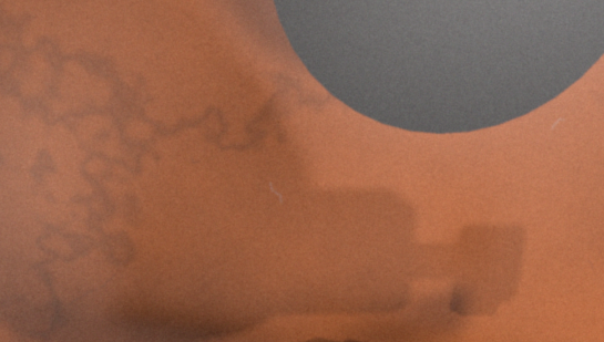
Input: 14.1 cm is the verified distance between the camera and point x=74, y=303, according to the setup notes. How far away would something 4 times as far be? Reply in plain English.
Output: That would be 56.4 cm.
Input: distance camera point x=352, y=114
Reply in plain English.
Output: 11.9 cm from the camera.
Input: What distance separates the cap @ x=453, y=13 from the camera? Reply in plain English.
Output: 7.9 cm.
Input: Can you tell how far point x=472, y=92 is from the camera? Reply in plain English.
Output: Depth: 8.4 cm.
